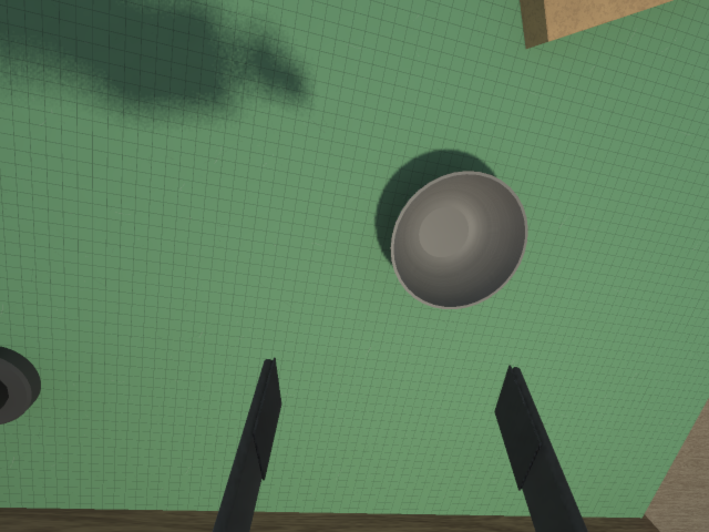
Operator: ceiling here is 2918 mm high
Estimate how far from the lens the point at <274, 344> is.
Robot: ~467 mm
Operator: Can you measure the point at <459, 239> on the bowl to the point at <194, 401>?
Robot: ~369 mm
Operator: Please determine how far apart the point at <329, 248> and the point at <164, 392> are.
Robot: ~261 mm
